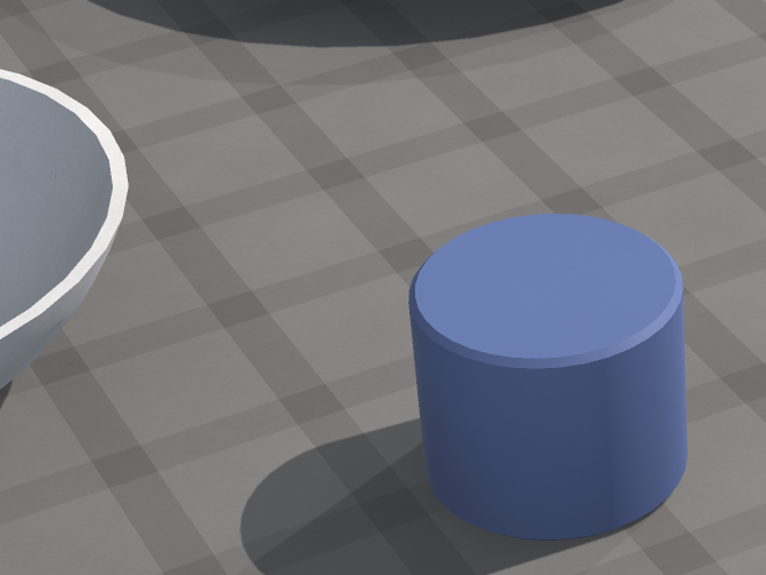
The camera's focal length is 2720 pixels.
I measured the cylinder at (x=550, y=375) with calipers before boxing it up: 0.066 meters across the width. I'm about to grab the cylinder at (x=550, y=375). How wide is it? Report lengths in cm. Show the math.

Actual size = 6.6 cm (your figure)
No estimate is needed, so the answer is 6.6 cm.
